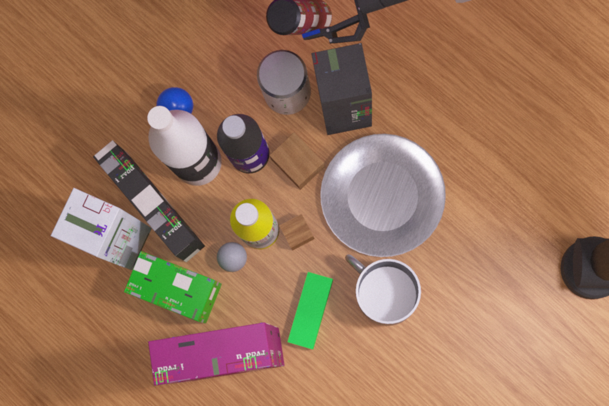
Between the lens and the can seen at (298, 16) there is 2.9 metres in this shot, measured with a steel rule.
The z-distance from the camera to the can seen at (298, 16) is 2.9 metres.
